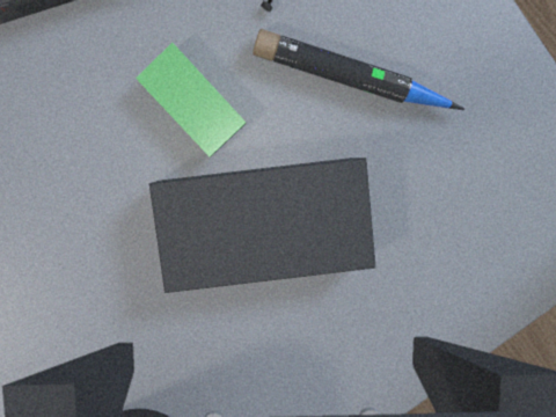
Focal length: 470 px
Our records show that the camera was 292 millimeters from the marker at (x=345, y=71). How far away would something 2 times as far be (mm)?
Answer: 584 millimeters
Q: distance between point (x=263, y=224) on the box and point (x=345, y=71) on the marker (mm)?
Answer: Around 108 millimeters
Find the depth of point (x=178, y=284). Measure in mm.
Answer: Around 283 millimeters
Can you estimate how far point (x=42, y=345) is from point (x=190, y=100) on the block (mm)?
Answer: Around 197 millimeters
